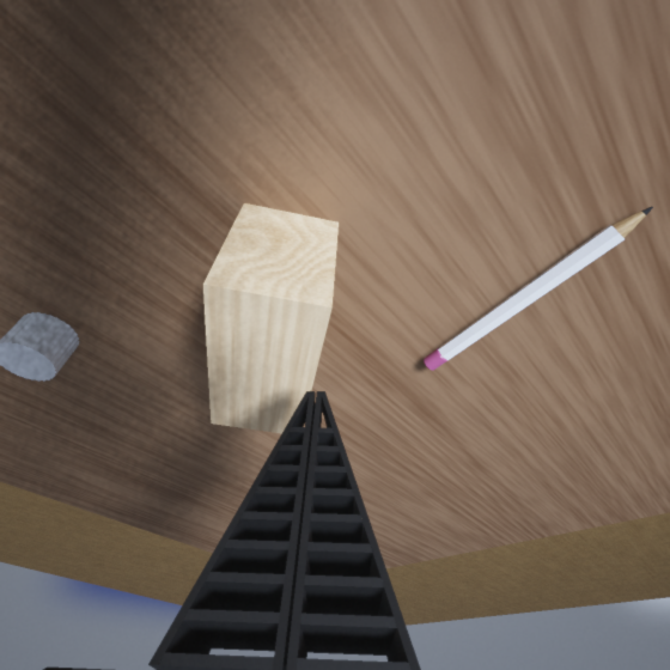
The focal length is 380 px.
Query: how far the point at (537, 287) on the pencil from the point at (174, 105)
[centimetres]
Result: about 18.1 cm
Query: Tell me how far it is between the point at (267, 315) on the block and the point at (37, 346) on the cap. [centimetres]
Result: about 16.4 cm
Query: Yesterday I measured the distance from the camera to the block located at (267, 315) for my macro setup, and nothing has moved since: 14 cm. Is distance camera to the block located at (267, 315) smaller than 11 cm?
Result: no
